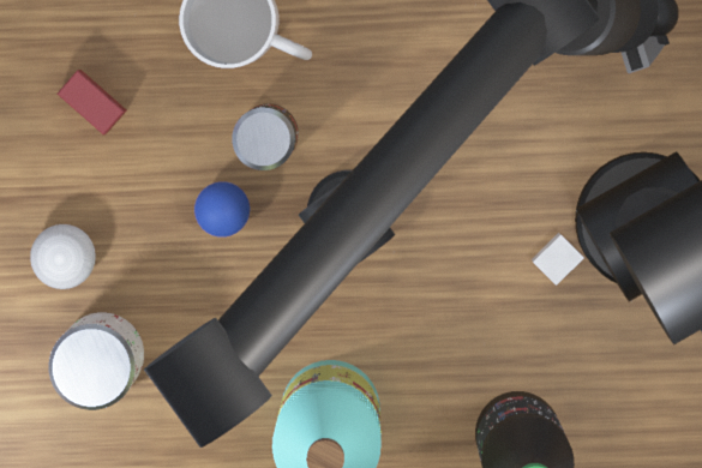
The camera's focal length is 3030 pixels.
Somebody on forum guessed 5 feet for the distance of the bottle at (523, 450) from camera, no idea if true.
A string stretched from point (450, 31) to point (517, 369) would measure 1 foot.
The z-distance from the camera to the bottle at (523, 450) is 8 feet.
